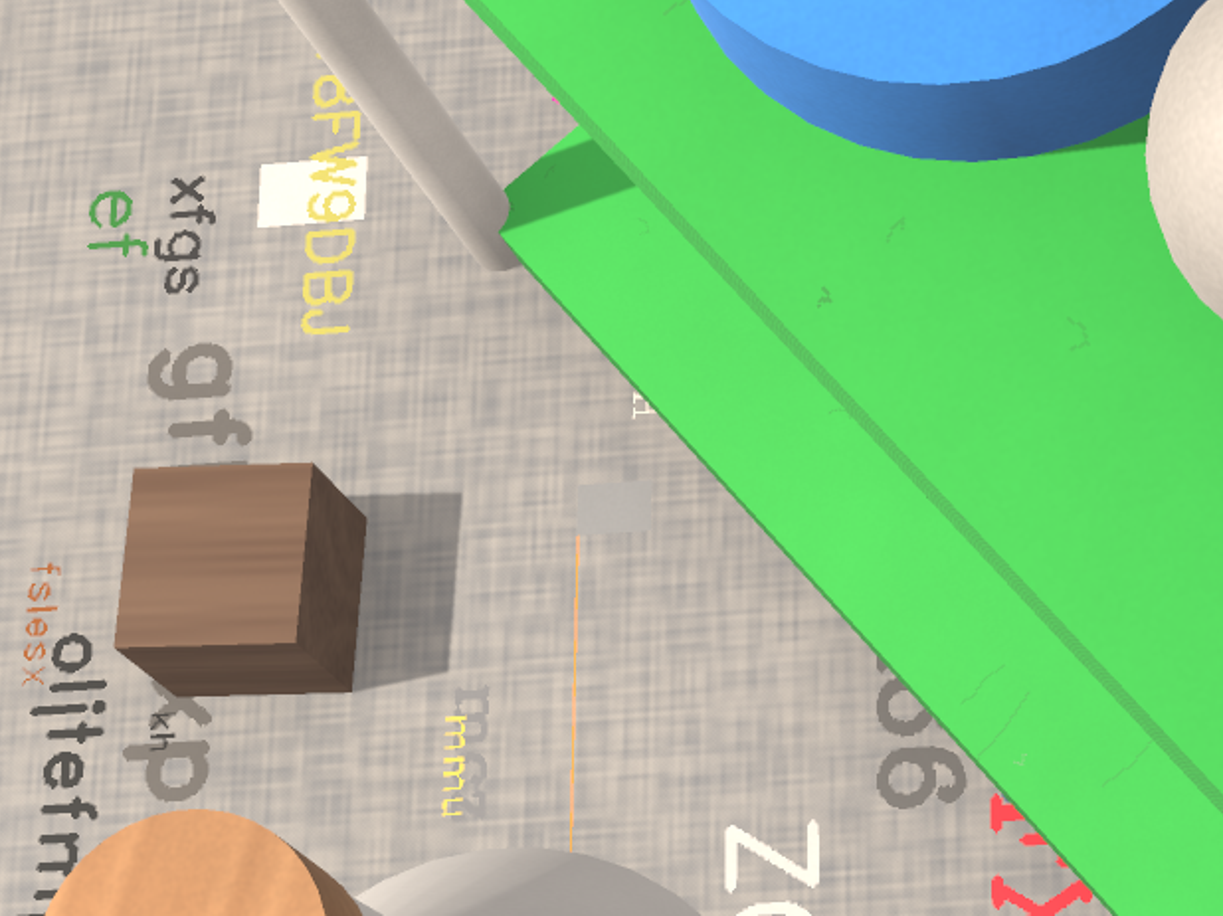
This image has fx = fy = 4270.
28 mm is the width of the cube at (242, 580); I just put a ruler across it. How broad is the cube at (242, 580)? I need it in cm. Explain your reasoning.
True size = 2.8 cm (your figure)
Answer: 2.8 cm
